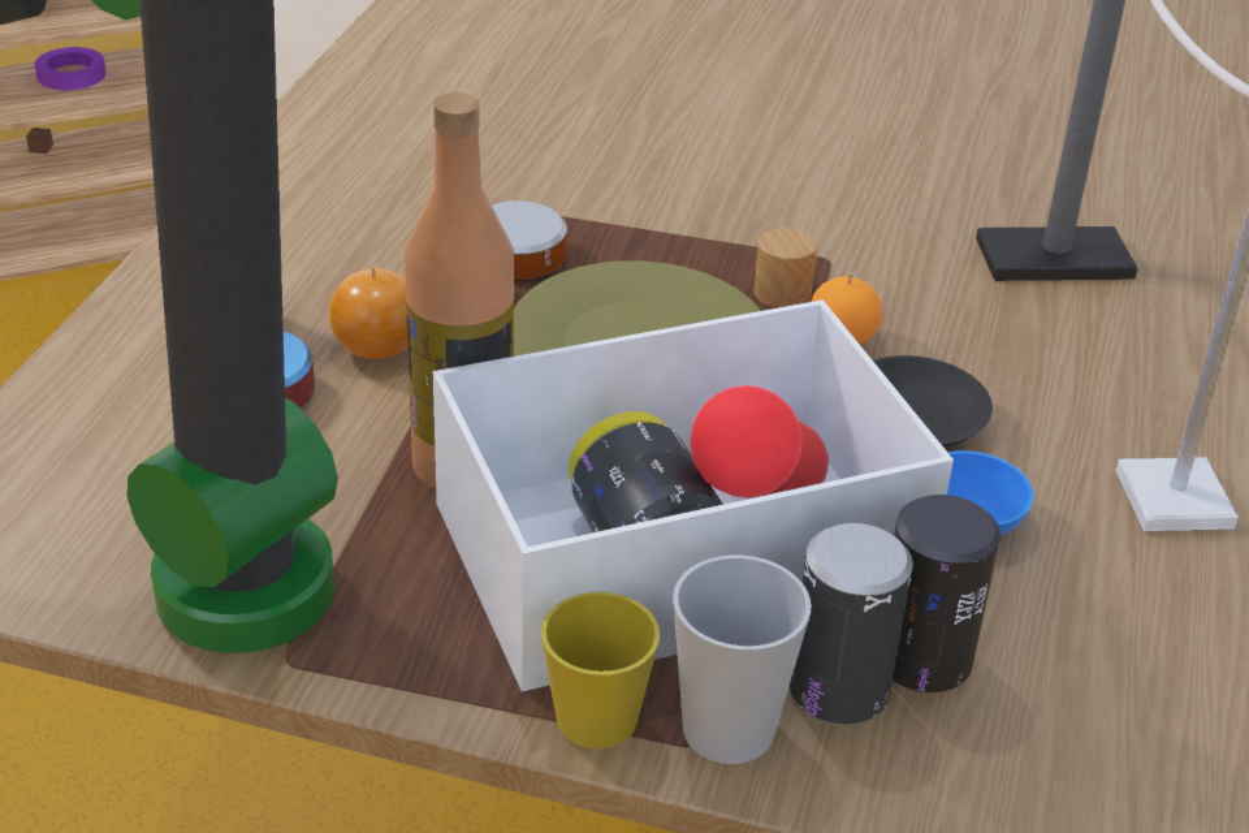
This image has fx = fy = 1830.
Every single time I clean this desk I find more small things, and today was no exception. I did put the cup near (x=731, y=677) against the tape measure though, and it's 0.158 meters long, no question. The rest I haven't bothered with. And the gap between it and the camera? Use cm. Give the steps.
Real size = 15.8 cm (given)
Edges: (738, 555), (753, 759)
Size in the image = sqrt((753 - 738)^2 + (759 - 555)^2) = 205 px
Distance from the camera = focal length * real size / size in the image = 1830 * 15.8 / 205 = 141.0 cm
